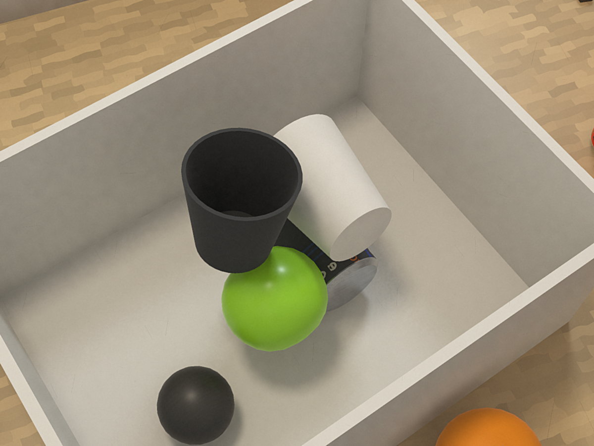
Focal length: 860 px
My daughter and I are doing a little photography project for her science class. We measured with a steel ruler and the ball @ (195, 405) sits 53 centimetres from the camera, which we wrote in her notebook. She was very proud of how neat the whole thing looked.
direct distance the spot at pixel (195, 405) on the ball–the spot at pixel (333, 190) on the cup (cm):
16
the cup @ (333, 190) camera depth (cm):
52
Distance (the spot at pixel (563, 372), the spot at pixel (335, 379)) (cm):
16
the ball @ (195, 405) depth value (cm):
53
